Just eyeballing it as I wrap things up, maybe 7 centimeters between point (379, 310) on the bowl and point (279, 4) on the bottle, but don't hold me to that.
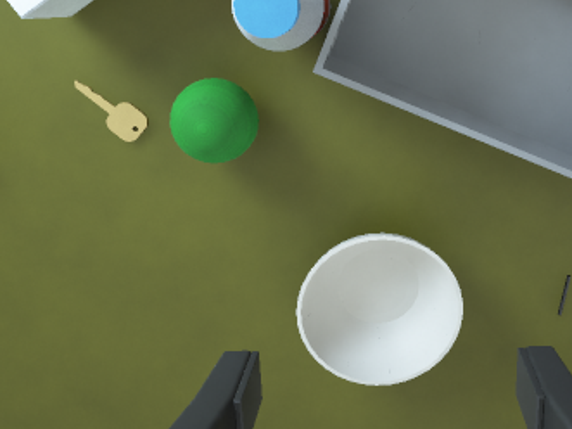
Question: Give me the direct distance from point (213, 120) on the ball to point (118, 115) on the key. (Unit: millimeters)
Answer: 96

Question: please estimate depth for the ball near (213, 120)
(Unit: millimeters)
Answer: 353

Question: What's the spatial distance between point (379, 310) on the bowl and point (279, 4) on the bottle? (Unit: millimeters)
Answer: 269

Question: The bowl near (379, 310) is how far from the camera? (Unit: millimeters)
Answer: 446

